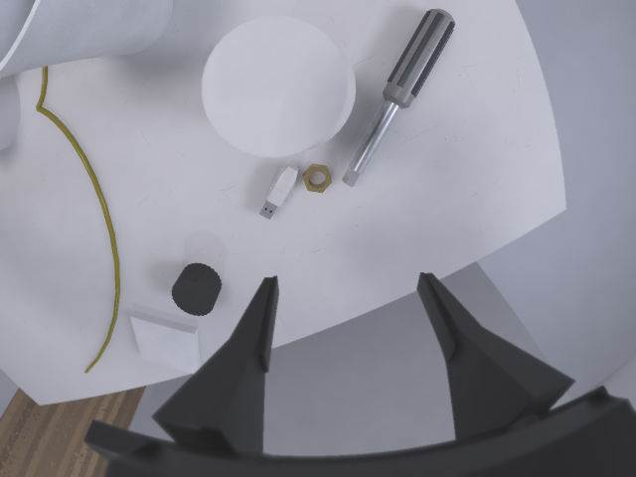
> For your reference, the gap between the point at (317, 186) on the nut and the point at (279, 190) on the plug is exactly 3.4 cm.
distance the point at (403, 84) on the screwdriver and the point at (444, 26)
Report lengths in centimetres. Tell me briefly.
6.3 cm
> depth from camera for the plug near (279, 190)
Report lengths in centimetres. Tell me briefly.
It's 24.3 cm away.
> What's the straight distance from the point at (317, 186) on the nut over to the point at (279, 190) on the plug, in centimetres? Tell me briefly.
Straight line: 3.4 cm.
